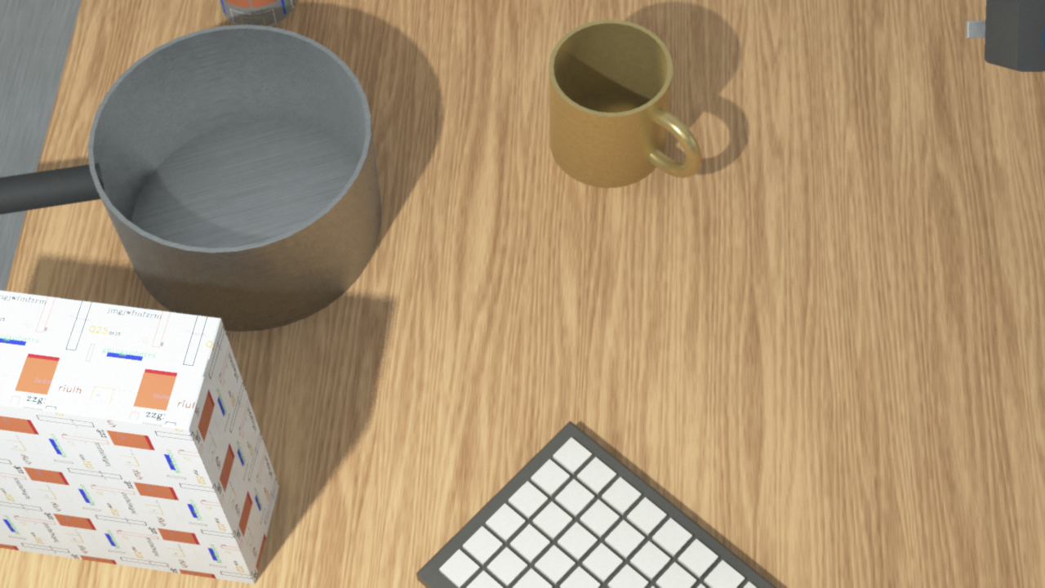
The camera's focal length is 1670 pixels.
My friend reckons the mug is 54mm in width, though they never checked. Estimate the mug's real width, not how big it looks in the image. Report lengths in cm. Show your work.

Distance from the camera: about 104.5 cm
Edge pixels: (549, 112), (670, 95)
Size in the image = sqrt((670 - 549)^2 + (112 - 95)^2) = 122 px
Physical size = distance from the camera * size in the image / focal length = 104.5 * 122 / 1670 = 7.6 cm
